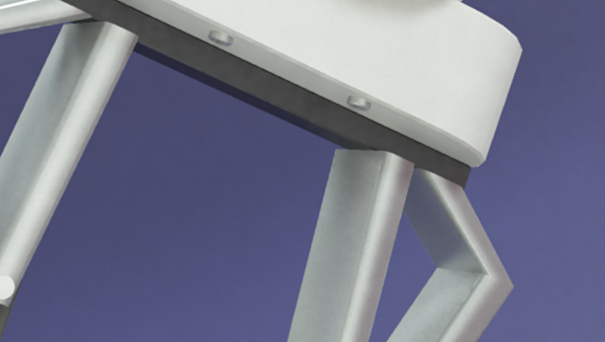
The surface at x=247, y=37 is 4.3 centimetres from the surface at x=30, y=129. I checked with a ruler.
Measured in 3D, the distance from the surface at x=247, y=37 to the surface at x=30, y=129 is 4.3 centimetres.
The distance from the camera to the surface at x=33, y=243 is 38 centimetres.
